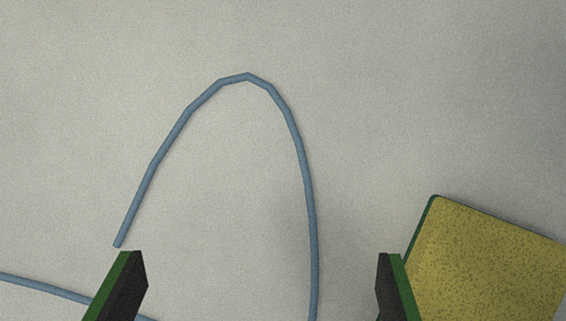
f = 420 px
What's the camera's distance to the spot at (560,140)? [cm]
22.1
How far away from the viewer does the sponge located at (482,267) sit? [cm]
20.3
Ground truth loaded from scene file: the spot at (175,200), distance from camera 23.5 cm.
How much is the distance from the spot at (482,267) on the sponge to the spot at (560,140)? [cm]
8.1
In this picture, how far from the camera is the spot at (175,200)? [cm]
23.5
